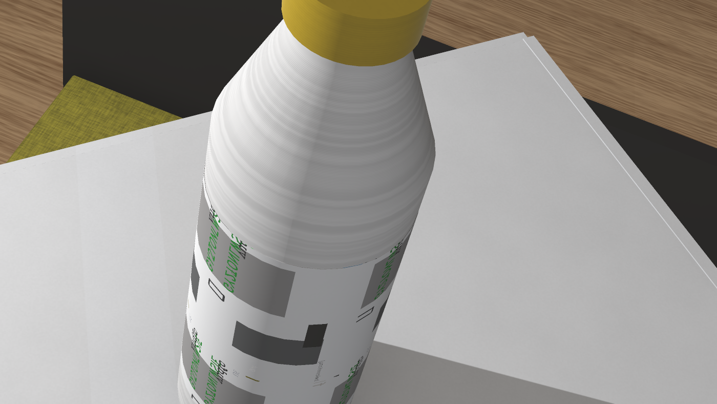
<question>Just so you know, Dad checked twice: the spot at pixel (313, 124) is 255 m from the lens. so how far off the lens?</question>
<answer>That 255 m doesn't fit this picture. I'd estimate 255mm.</answer>
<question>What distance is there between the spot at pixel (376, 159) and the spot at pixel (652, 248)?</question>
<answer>202mm</answer>
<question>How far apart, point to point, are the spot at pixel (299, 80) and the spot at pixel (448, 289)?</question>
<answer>169mm</answer>
